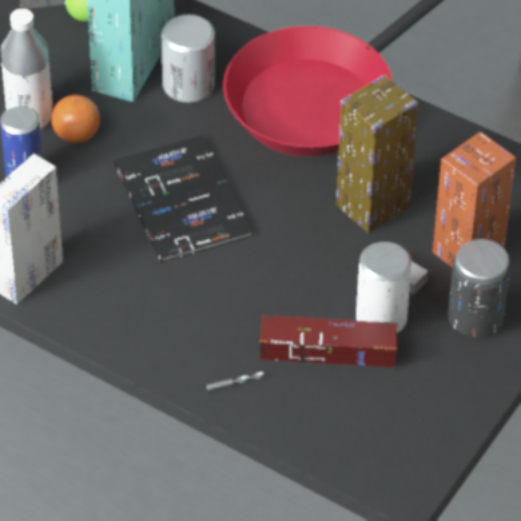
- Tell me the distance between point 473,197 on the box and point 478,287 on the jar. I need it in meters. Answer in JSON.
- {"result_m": 0.12}
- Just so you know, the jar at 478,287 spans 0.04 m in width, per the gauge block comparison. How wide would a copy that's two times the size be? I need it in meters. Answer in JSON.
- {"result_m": 0.08}
